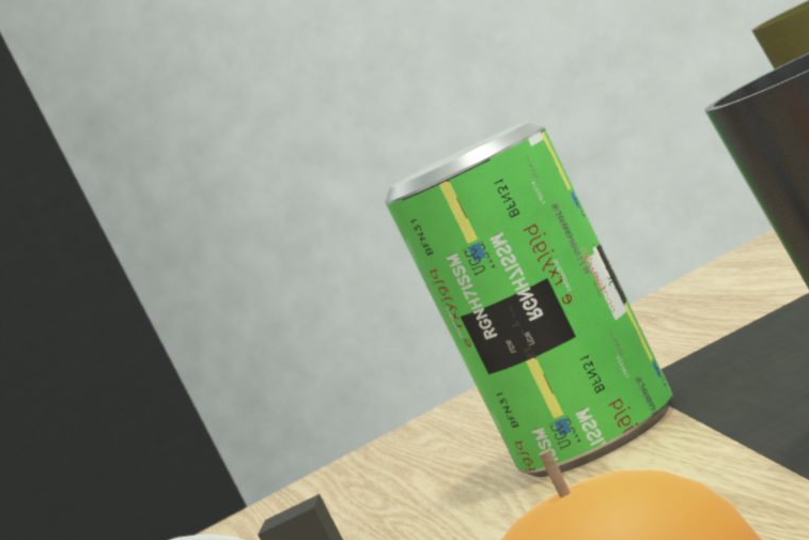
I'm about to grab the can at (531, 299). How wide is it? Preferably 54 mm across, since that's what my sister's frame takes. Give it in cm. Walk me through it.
Depth: about 70.8 cm
Edge pixels: (454, 341), (609, 264)
Span in the image = sqrt((609 - 454)^2 + (341 - 264)^2) = 173 px
Focal length: about 1910 px
Physical span = depth * span in the image / focal length = 70.8 * 173 / 1910 = 6.4 cm
